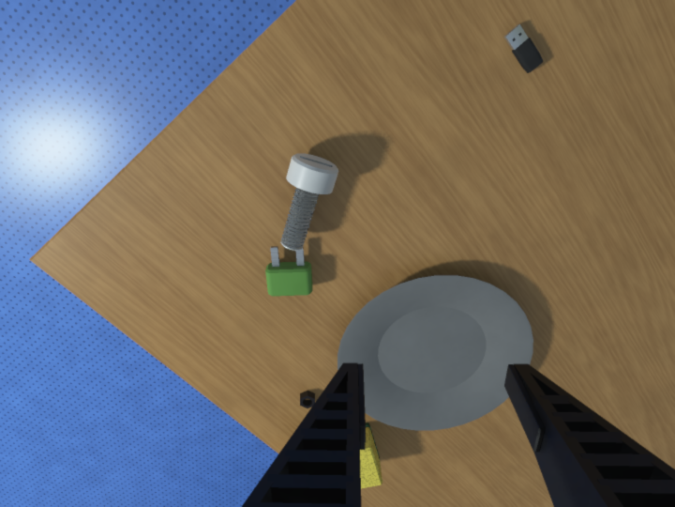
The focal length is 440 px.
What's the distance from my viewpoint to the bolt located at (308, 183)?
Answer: It's 33.2 centimetres away.
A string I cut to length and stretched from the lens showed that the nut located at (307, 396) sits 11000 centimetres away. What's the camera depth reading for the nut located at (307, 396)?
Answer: About 46.5 centimetres, going by the photo. Is 11000 centimetres a typo?
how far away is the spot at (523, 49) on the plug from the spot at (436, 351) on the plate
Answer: It's about 28 centimetres.
